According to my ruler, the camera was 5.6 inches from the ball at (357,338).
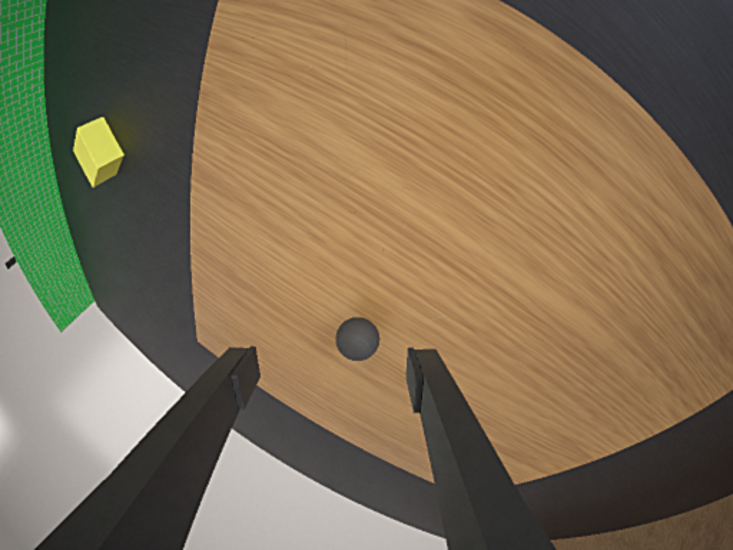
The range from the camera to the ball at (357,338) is 5.6 inches.
